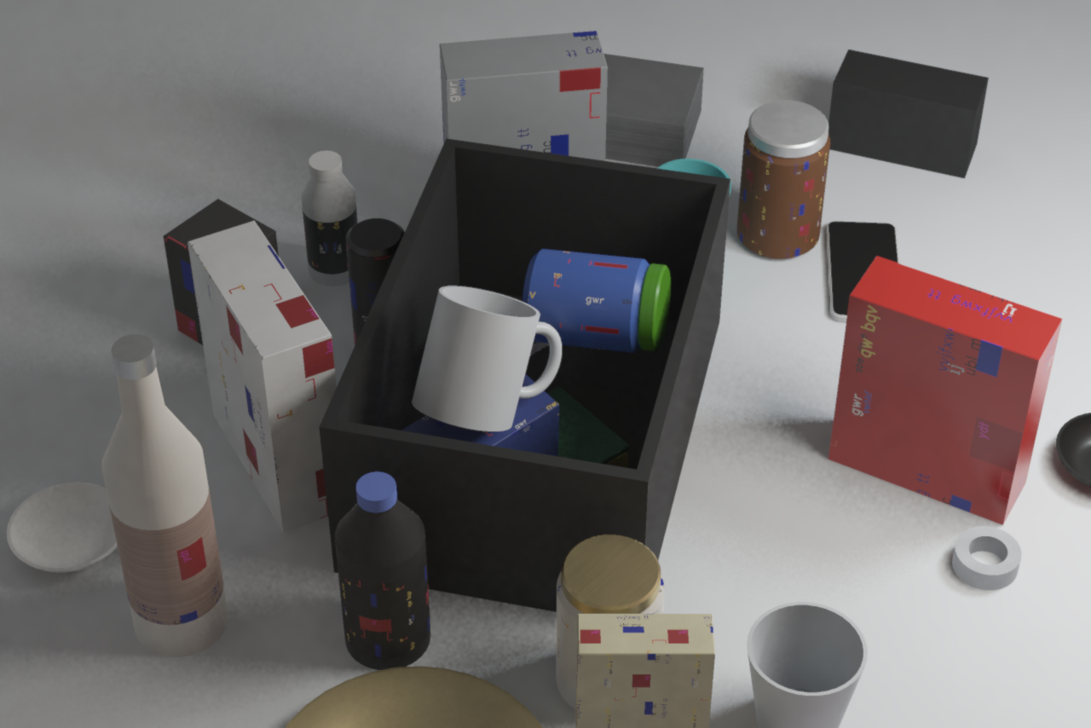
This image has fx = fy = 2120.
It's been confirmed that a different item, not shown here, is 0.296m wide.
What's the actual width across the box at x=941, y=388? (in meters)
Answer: 0.17 meters
